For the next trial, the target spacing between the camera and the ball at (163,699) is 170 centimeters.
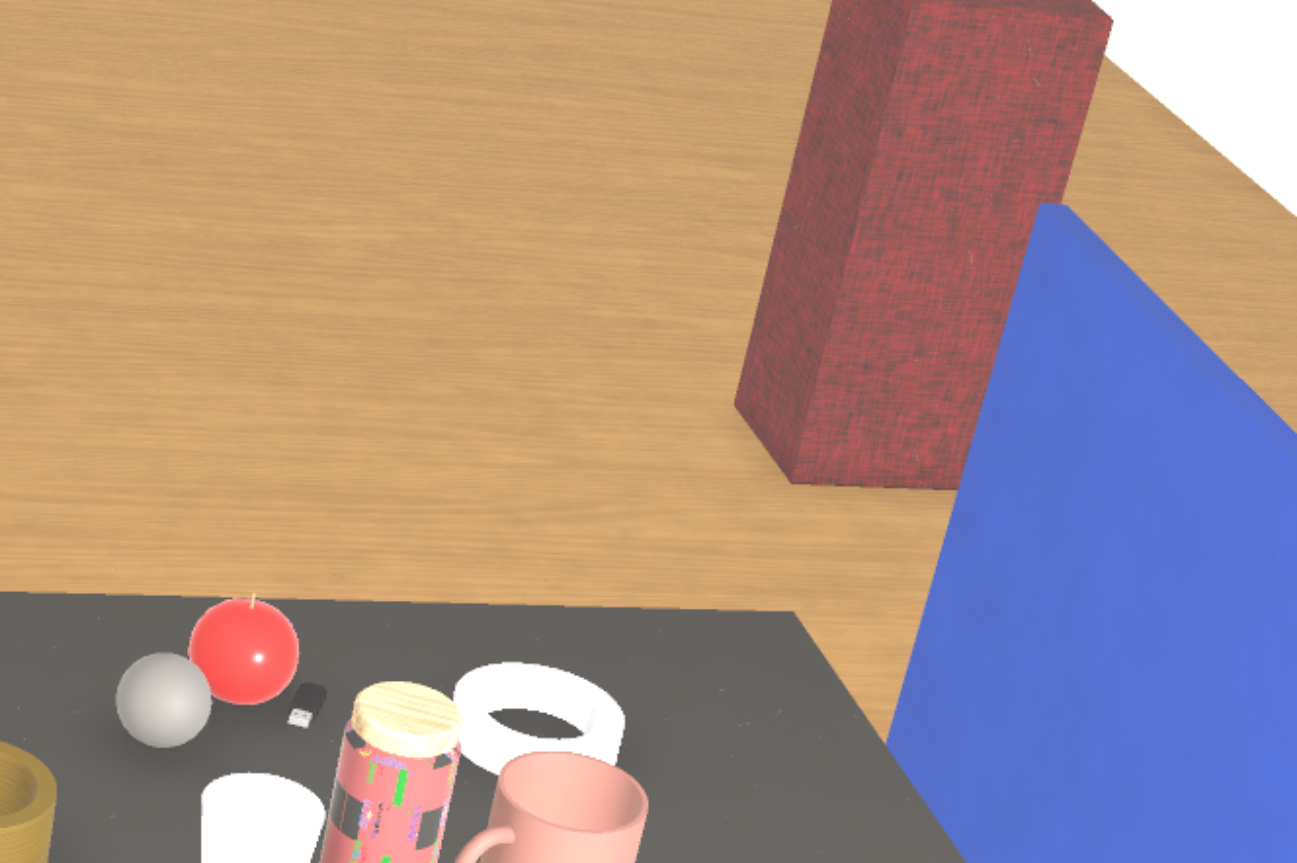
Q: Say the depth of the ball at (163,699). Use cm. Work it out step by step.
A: Actual size ≈ 5.4 cm
Edges: (118, 699), (209, 699)
Size in pixels = 209 - 118 = 91 px
Focal length ≈ 3410 px
Depth = focal length * actual size / size in pixels = 3410 * 5.4 / 91 = 202.4 cm
